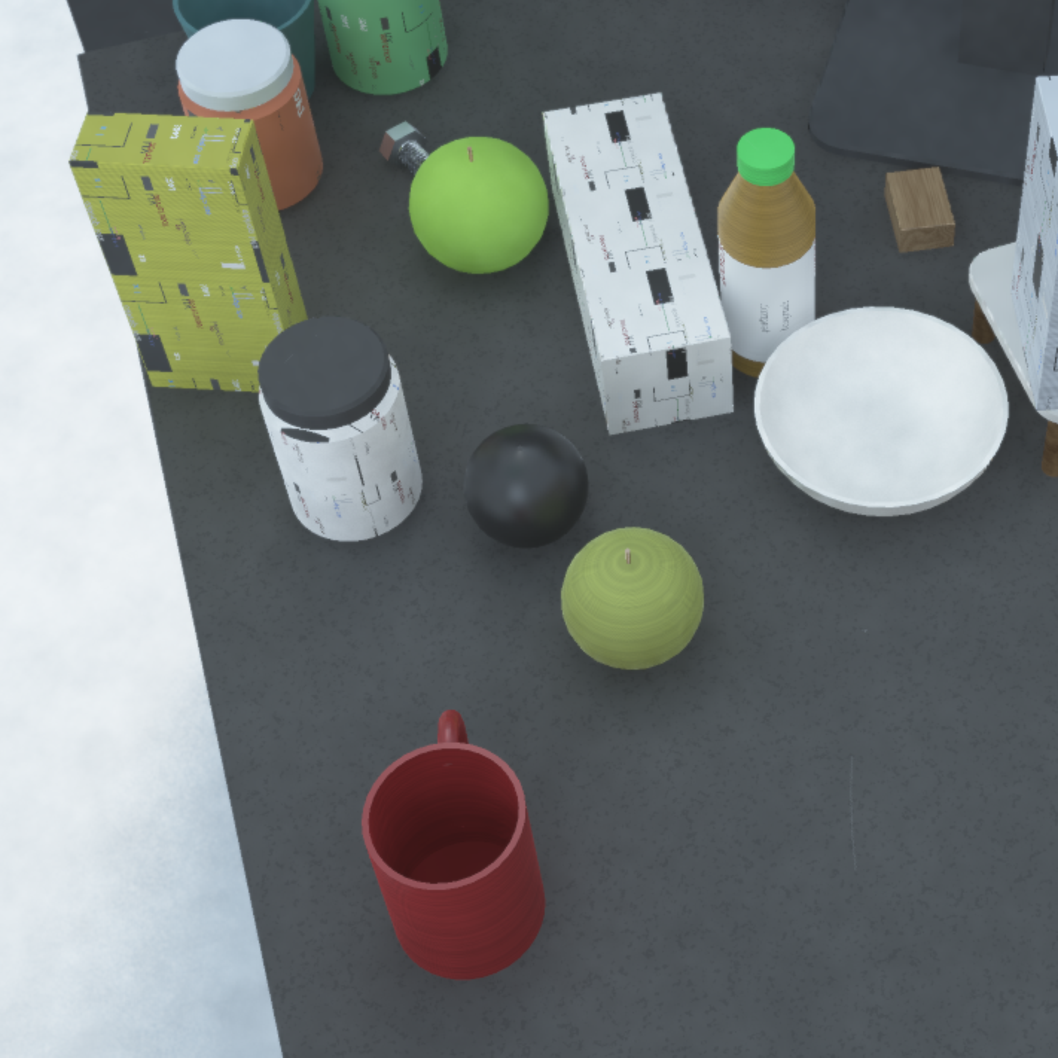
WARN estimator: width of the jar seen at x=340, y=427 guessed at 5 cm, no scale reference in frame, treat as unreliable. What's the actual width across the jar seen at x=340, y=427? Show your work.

Distance ≈ 112.6 cm
Opposite edges: (274, 449), (406, 407)
Span in the image = √((406 - 274)² + (449 - 407)²) = 139 px
Focal length ≈ 2180 px
Actual span = distance × span in the image / focal length = 112.6 × 139 / 2180 = 7.2 cm
